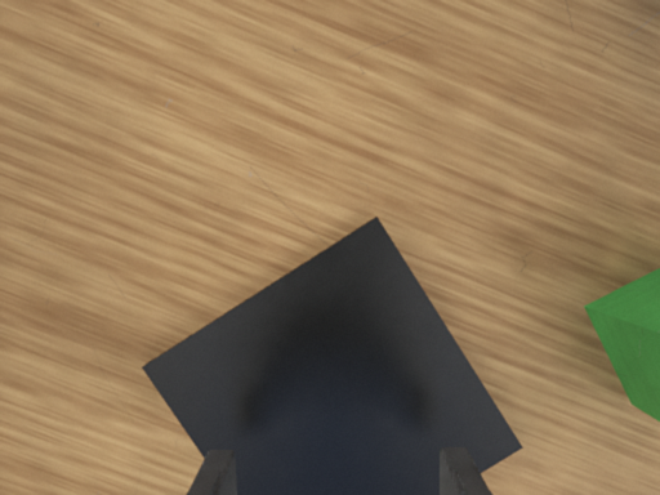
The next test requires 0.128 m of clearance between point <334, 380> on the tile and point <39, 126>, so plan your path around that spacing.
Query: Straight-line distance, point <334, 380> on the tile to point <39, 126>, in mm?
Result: Around 117mm.
